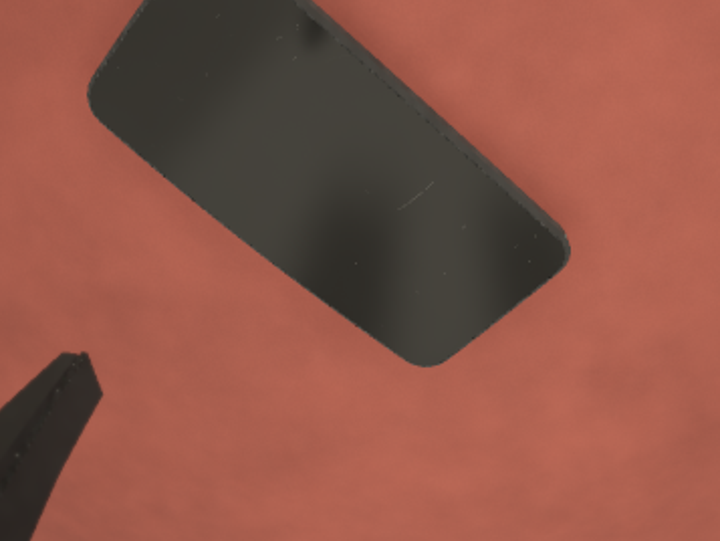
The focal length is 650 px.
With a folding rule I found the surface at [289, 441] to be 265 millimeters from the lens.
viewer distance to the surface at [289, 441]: 265 millimeters.
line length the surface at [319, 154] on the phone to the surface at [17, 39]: 107 millimeters.
